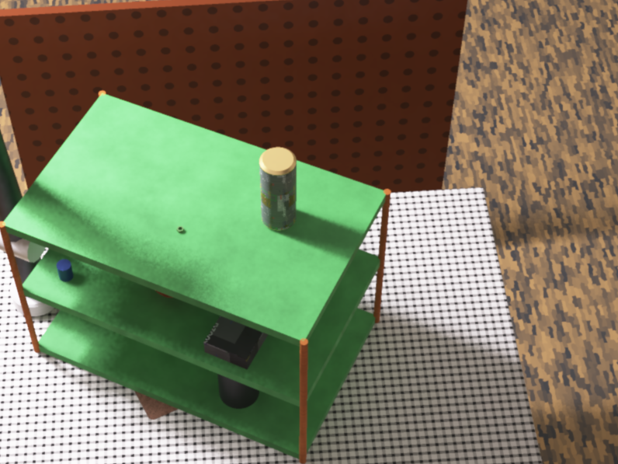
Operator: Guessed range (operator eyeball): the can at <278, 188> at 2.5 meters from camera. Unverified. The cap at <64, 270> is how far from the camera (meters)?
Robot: 2.1
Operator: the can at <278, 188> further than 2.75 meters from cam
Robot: No
